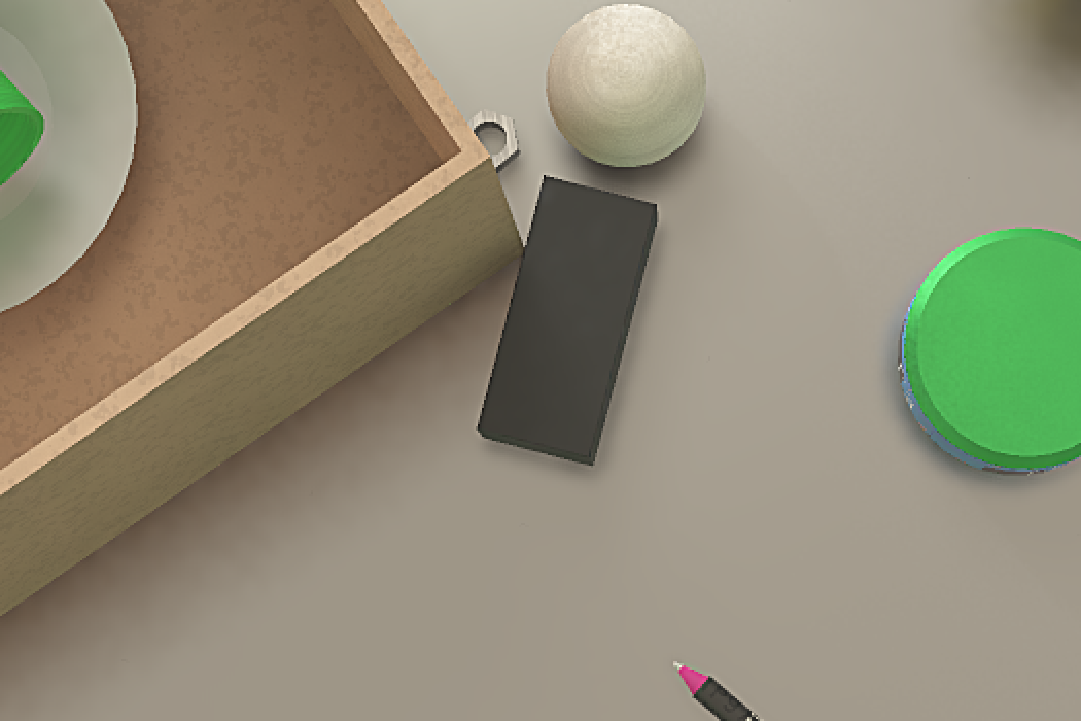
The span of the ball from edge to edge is 55 millimeters.
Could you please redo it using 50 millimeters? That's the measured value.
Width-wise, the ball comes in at 50 millimeters.
